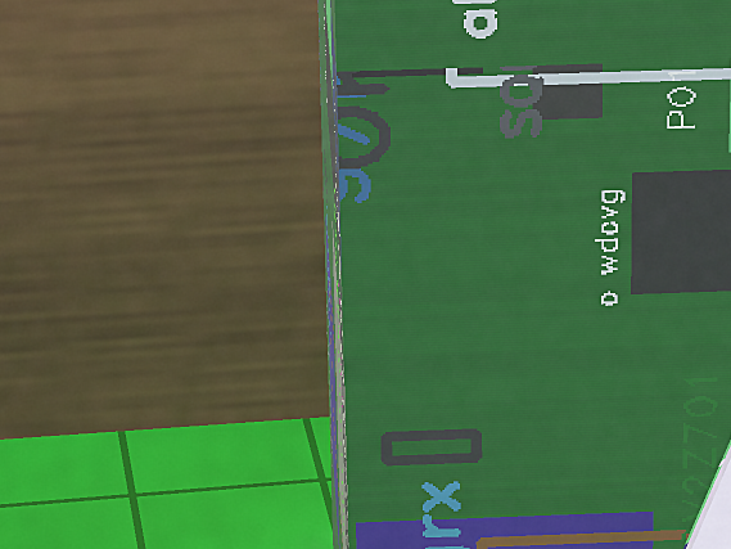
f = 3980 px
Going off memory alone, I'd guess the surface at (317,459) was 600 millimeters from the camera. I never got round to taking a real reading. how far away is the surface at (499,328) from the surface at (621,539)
They're about 28 millimeters apart.
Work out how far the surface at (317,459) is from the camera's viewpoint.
About 630 millimeters from the camera.
